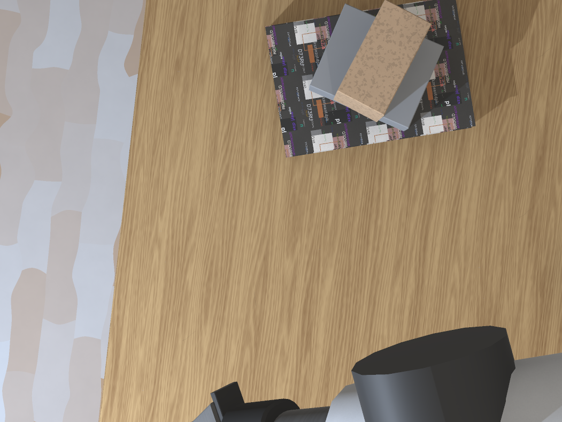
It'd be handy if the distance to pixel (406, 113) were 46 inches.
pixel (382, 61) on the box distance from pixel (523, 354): 14 inches
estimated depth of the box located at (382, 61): 32 inches
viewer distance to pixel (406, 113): 35 inches
